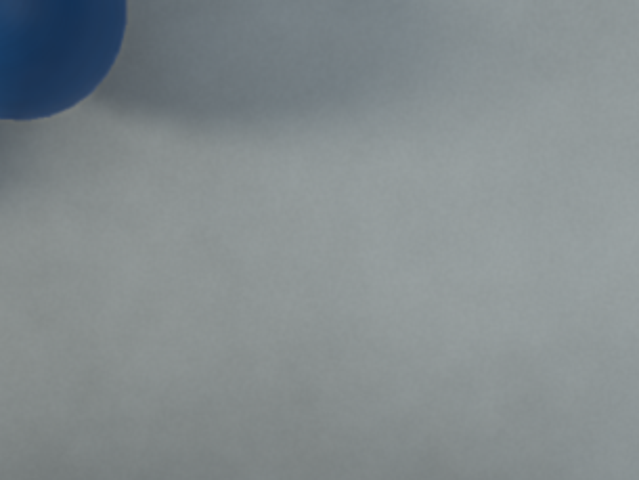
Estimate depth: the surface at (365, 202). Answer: 19.9 centimetres
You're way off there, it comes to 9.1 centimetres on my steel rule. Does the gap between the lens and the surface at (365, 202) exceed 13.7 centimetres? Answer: No
